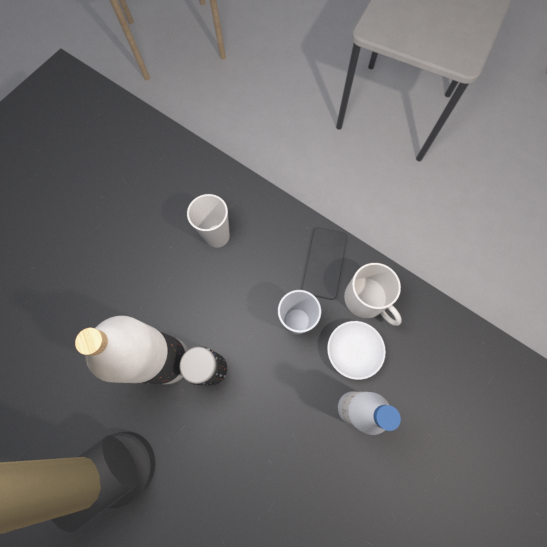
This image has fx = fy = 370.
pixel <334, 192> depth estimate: 158 centimeters
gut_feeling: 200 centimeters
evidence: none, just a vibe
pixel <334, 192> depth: 158 centimeters
